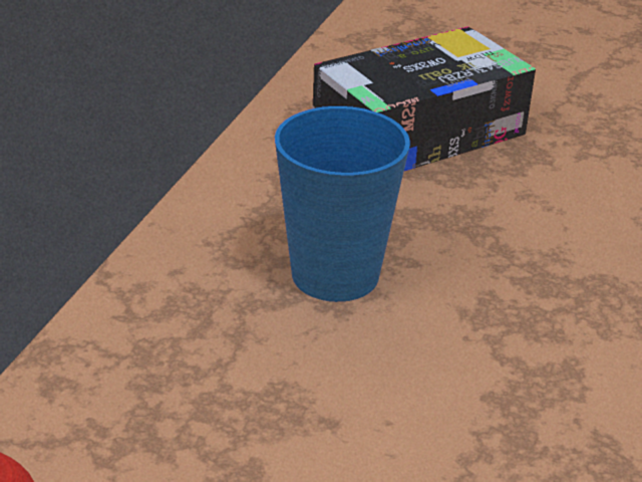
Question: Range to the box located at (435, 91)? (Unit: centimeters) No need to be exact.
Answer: About 92 centimeters

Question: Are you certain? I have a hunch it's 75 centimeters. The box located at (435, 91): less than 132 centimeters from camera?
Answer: Yep

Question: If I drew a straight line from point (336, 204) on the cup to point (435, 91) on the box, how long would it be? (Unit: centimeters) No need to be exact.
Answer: About 22 centimeters

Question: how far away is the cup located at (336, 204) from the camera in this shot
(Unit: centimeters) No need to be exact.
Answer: About 74 centimeters

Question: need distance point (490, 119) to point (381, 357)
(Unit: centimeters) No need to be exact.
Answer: About 29 centimeters

